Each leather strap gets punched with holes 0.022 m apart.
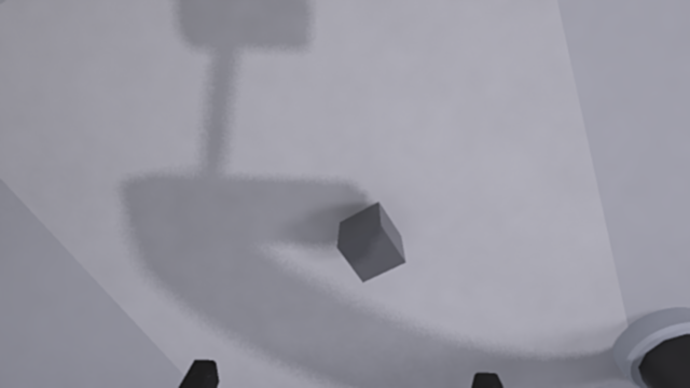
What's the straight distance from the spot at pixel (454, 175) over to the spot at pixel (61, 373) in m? 0.461 m
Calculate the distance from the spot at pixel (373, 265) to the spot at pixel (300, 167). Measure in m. 0.093 m
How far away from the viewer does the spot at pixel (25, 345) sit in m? 0.384 m
